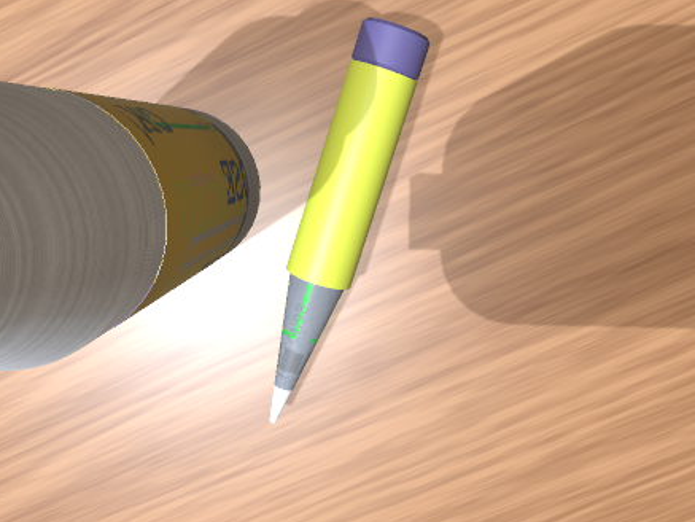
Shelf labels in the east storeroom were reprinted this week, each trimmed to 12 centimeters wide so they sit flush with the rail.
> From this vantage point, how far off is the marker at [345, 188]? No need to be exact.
17 centimeters
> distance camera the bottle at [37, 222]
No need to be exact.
9 centimeters
